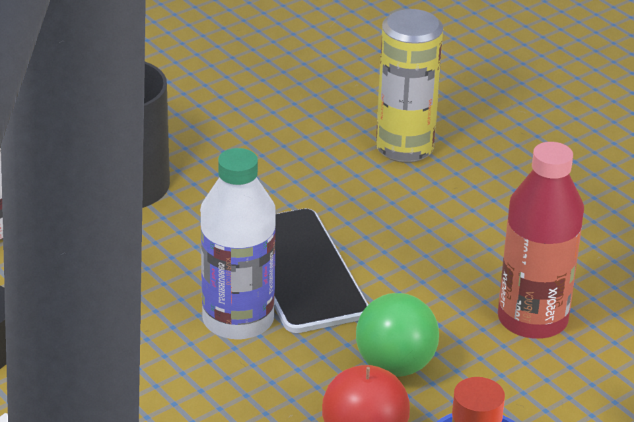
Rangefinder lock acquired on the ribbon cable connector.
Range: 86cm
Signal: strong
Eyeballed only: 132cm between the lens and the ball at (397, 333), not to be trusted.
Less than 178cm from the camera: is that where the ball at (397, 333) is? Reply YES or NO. YES.
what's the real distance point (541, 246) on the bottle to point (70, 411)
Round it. ~51cm.
